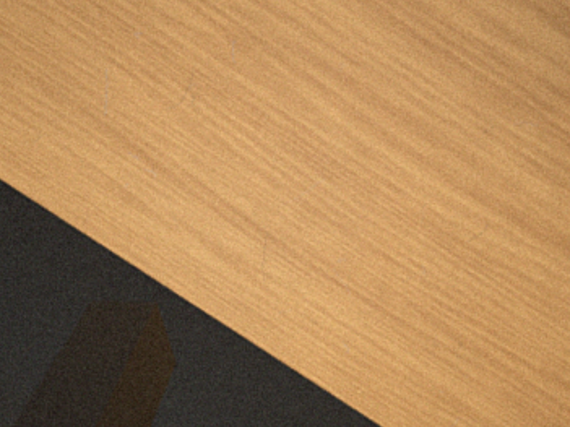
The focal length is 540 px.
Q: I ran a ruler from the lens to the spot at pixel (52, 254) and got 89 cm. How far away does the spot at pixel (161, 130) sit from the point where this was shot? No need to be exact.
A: 48 cm
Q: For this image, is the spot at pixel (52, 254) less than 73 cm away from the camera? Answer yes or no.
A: No
